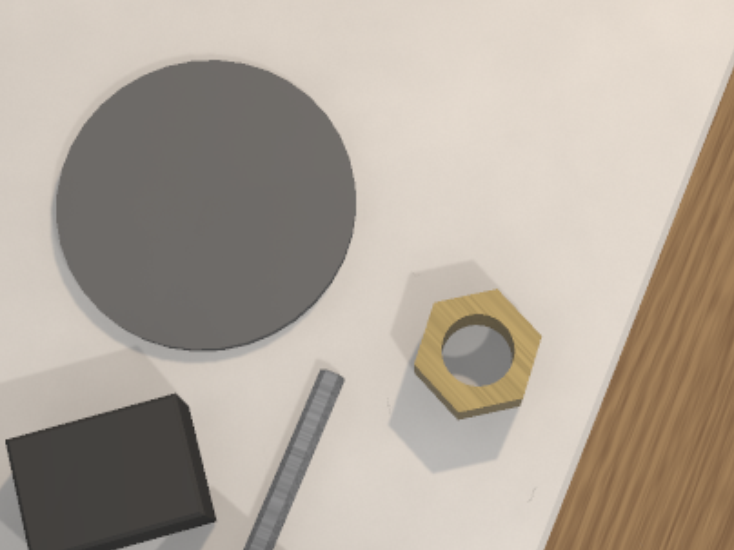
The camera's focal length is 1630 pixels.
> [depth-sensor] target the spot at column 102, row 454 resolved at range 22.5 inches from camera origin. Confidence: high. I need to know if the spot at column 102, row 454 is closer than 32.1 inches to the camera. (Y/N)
Y
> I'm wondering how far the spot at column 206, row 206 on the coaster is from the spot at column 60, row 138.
2.5 inches
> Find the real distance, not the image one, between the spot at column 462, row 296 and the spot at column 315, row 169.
3.1 inches
